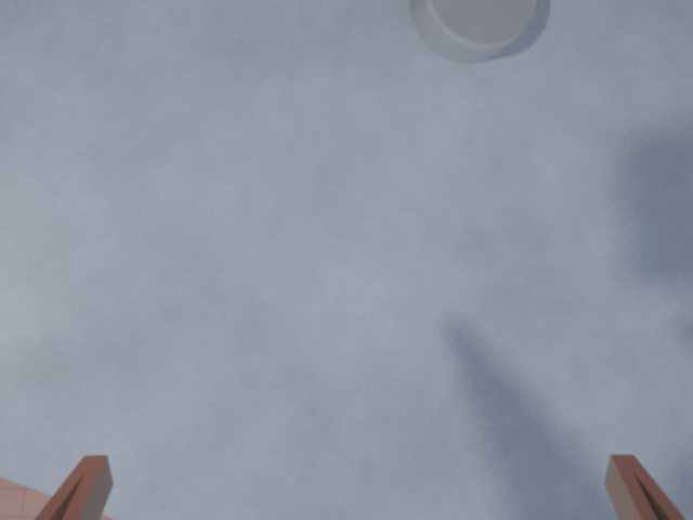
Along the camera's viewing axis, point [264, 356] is 25.5 centimeters out.
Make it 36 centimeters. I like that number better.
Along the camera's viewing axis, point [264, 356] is 25.5 centimeters out.
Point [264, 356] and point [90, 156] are 9.4 centimeters apart.
